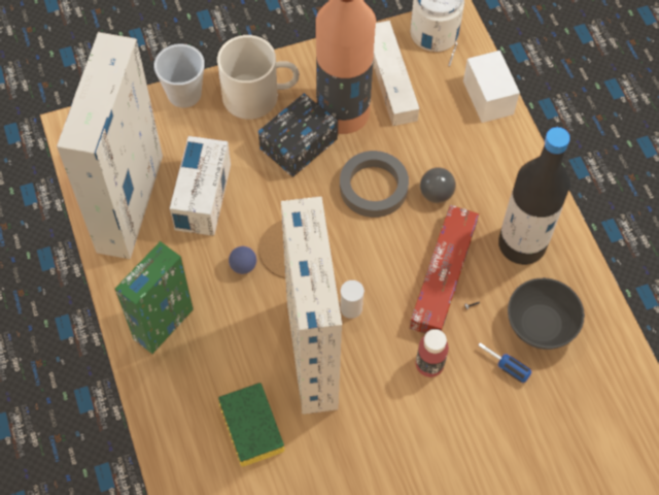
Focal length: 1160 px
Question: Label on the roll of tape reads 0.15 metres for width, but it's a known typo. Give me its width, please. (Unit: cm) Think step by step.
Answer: Depth ~ 181.1 cm
Edge pixels: (340, 184), (408, 184)
Size in the image = 408 - 340 = 68 px
Actual size = depth * size in the image / focal length = 181.1 * 68 / 1160 = 10.6 cm
